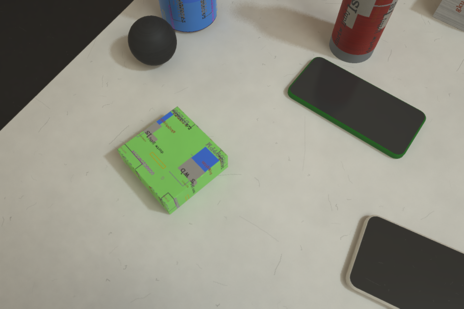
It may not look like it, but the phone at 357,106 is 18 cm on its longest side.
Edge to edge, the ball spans 6.7 cm.
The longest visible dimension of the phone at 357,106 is 18 cm.
